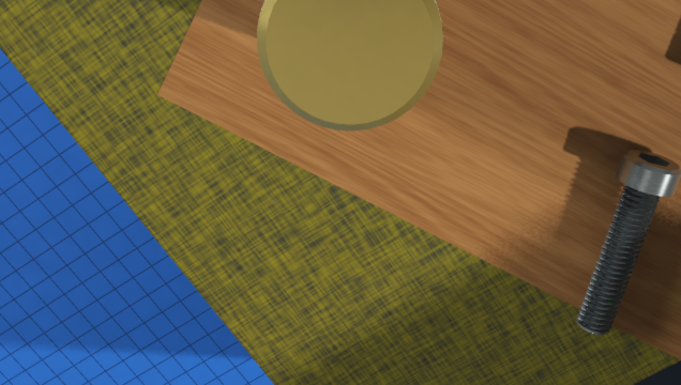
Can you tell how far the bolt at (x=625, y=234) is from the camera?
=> 47.6 centimetres.
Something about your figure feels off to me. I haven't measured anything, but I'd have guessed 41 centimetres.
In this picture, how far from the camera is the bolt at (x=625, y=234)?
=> 47.6 centimetres.
